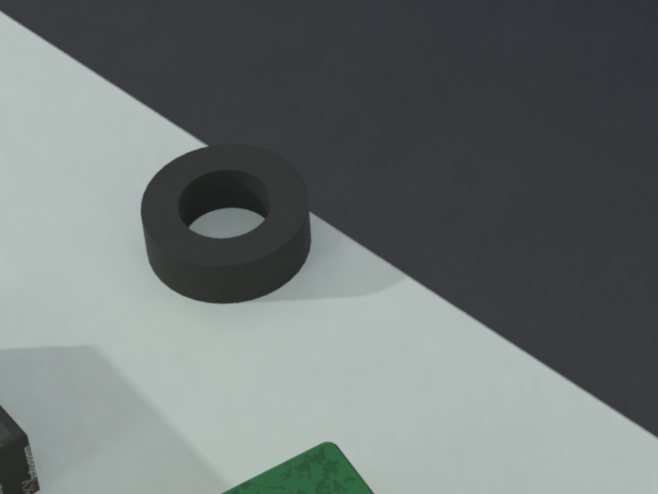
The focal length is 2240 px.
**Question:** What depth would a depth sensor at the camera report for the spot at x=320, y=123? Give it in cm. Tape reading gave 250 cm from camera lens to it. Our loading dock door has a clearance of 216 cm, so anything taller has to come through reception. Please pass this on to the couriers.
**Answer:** 250 centimetres

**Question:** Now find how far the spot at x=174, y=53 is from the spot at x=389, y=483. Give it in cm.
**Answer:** Roughly 176.3 centimetres

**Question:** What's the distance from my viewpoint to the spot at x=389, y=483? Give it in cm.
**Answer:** Roughly 86.7 centimetres

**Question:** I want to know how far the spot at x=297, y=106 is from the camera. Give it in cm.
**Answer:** Roughly 252 centimetres

